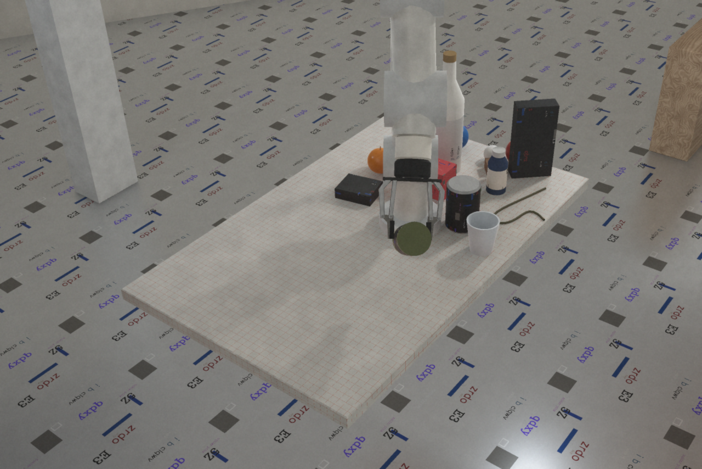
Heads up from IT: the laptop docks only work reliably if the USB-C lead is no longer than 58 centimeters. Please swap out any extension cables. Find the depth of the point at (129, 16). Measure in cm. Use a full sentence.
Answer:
The z-distance from the camera to the point at (129, 16) is 494 centimeters.
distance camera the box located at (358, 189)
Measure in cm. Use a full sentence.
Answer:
The camera is separated from the box located at (358, 189) by 198 centimeters.
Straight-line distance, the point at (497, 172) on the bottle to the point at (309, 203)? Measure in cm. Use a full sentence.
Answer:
The 3D distance between the point at (497, 172) on the bottle and the point at (309, 203) comes to 44 centimeters.
